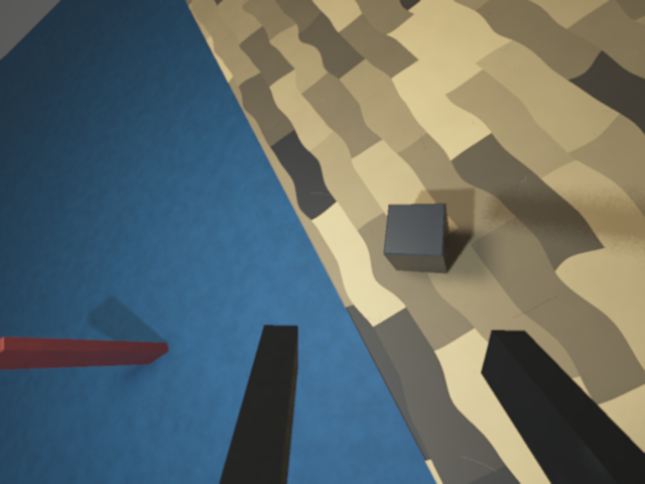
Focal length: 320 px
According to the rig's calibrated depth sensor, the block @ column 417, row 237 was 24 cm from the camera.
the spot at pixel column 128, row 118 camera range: 164 cm
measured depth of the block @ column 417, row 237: 24 cm
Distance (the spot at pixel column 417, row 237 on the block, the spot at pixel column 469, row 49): 24 cm
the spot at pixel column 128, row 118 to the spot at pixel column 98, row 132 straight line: 23 cm
